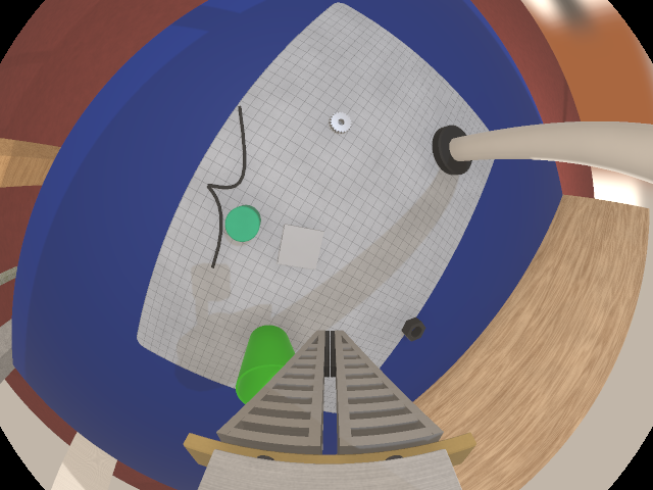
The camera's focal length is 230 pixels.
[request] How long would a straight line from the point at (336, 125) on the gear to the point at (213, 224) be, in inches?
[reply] 8.5
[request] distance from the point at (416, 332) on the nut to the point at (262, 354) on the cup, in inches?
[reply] 11.7
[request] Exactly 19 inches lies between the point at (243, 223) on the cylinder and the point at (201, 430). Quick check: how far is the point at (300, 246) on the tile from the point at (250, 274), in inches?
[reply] 3.2
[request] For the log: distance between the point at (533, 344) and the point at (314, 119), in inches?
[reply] 25.2
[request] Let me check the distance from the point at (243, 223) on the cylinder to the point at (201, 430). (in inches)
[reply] 19
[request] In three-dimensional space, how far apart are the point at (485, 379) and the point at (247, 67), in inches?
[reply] 29.6
